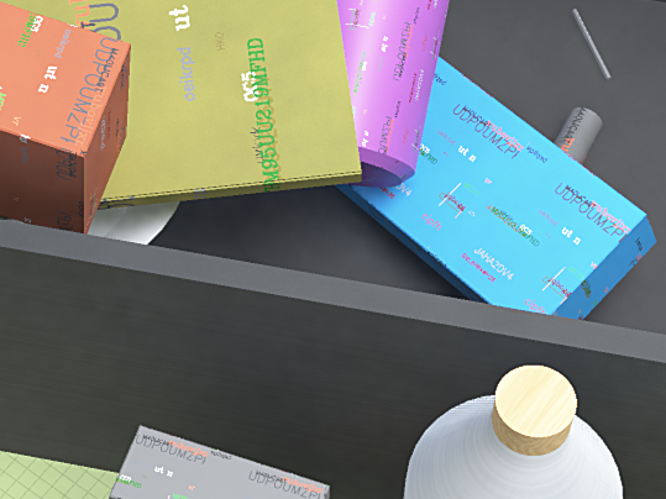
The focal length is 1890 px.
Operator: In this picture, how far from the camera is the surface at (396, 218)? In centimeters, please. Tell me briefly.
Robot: Roughly 105.8 cm from the viewpoint.
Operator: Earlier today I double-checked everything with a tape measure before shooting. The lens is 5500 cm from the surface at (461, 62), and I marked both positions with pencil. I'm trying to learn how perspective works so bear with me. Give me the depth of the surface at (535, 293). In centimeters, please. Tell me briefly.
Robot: That's 101.4 cm.
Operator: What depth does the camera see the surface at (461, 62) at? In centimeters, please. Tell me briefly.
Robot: It looks closer to 117.4 cm, so I'd double-check that 5500 cm.
